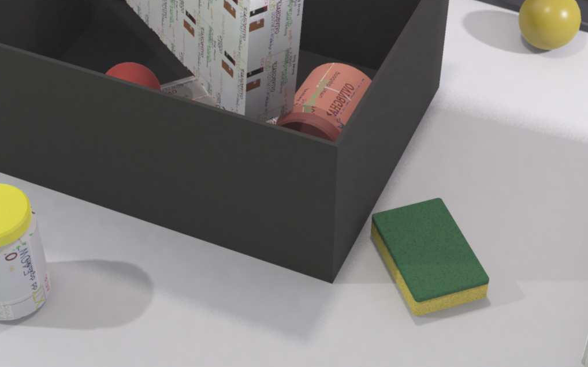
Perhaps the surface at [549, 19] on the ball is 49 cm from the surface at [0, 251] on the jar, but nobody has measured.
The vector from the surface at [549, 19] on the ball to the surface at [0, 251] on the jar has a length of 63.3 cm.
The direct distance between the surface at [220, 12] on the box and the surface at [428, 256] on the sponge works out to 28.5 cm.
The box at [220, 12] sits 102.7 cm from the camera.
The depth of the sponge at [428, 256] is 105.4 cm.
